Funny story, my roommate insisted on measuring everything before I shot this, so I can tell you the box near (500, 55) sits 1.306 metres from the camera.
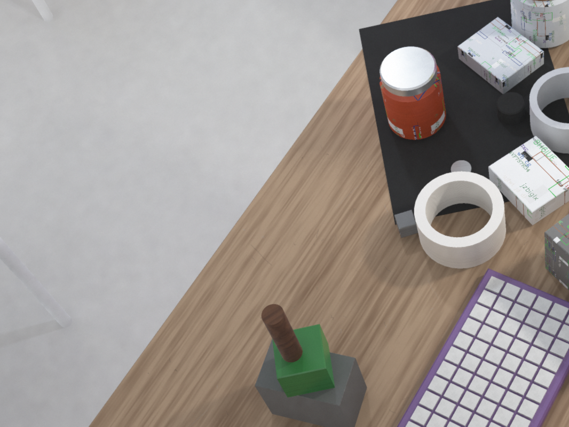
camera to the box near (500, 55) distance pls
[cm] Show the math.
Depth = 130.6 cm (your figure)
There's nothing to calculate: the depth is 130.6 cm.
